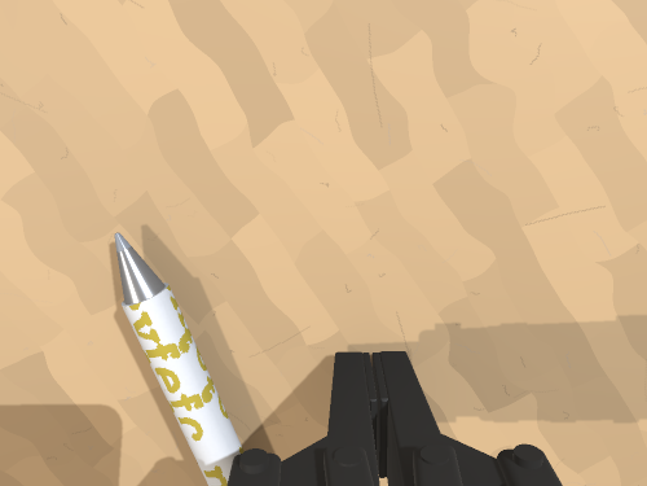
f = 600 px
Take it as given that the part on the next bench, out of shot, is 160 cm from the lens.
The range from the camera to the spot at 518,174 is 12.8 cm.
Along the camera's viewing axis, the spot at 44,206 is 13.3 cm out.
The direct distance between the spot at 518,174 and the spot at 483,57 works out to 2.5 cm.
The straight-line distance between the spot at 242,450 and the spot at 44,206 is 7.2 cm.
